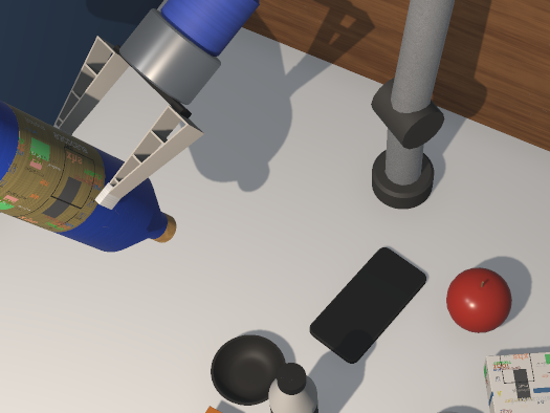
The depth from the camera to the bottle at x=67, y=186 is 1044mm.
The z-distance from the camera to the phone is 1412mm.
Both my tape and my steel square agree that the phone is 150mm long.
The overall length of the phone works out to 150mm.
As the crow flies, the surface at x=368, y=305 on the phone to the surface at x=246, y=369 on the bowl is 165mm.
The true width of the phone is 71mm.
